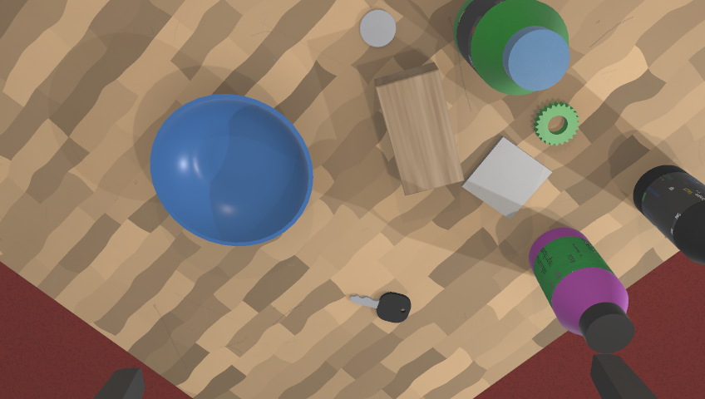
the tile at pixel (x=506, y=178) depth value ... 436mm
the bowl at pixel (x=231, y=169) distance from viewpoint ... 433mm
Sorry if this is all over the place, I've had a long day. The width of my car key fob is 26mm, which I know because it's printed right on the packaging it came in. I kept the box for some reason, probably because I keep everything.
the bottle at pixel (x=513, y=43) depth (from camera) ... 292mm
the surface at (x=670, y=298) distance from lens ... 1442mm
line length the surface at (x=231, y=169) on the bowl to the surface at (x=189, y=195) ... 36mm
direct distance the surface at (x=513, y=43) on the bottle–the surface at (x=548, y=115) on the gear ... 134mm
